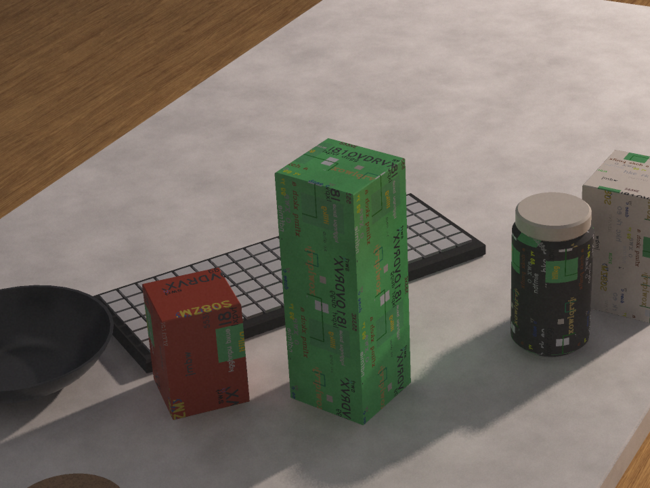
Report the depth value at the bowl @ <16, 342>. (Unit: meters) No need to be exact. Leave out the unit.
1.39
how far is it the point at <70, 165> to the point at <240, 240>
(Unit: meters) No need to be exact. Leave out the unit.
1.66
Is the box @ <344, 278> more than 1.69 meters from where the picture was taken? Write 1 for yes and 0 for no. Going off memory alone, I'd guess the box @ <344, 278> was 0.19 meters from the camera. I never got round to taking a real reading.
0.
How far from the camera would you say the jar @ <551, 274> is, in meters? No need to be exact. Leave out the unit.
1.29
